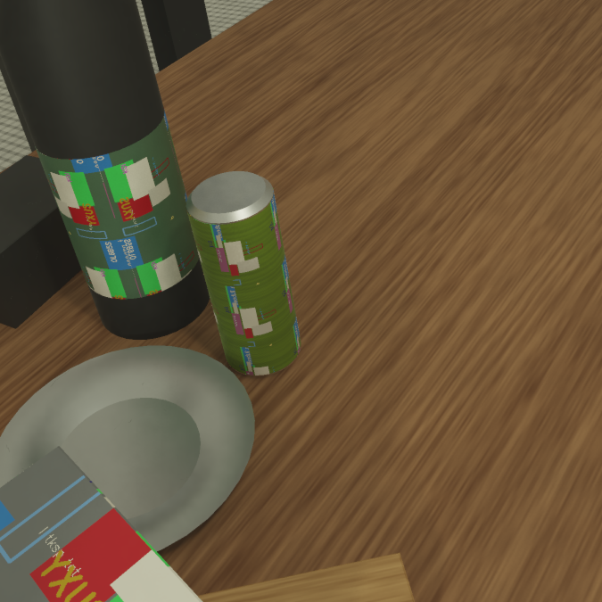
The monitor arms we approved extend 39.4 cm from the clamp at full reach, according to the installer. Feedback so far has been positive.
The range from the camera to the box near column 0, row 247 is 57.3 cm.
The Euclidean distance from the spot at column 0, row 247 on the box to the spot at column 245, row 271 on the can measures 21.9 cm.
